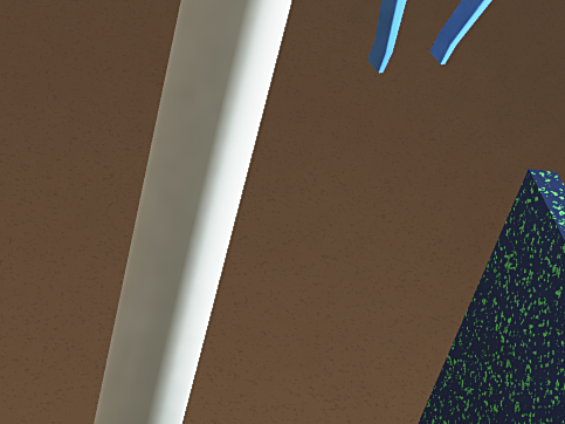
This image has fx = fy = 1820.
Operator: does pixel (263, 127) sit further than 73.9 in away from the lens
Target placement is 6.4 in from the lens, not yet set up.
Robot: Yes
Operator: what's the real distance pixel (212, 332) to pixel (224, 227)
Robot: 62.6 in
